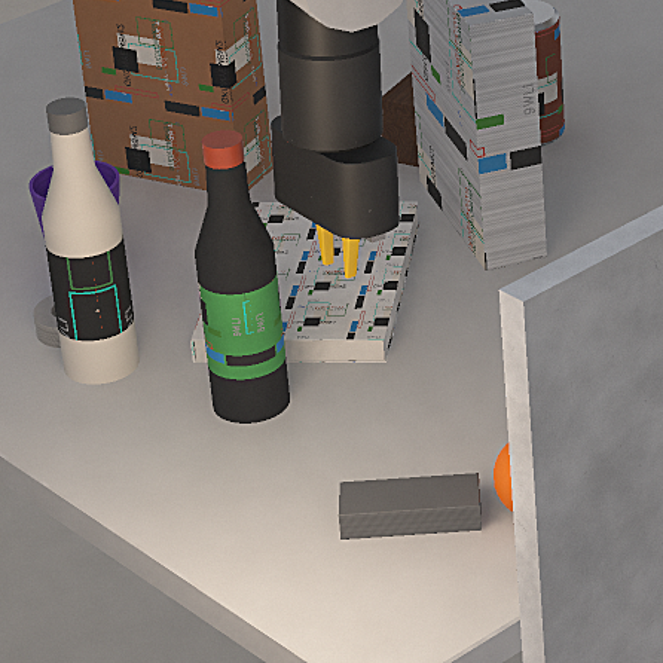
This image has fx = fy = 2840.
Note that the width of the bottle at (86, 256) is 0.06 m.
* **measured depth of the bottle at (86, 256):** 2.28 m
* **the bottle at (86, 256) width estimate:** 0.06 m
